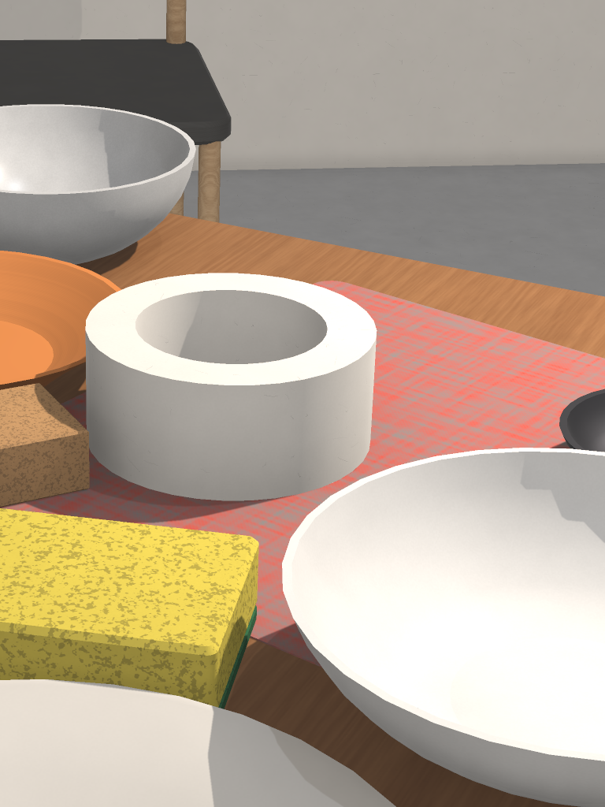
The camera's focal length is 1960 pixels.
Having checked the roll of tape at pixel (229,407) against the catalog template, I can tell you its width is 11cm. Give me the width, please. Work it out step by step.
Physical span = 11.0 cm (as stated)
No estimate is needed, so the answer is 11.0 cm.
